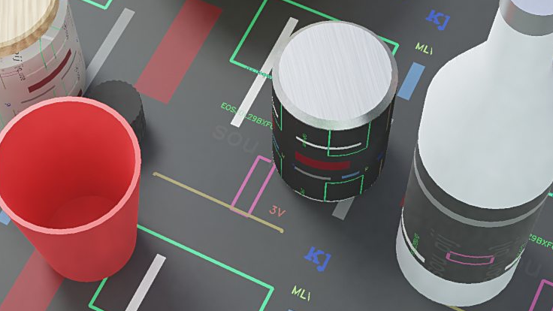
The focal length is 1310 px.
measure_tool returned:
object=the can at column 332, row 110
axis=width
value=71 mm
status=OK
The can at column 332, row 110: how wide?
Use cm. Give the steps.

Real size = 7.1 cm (given)
Answer: 7.1 cm
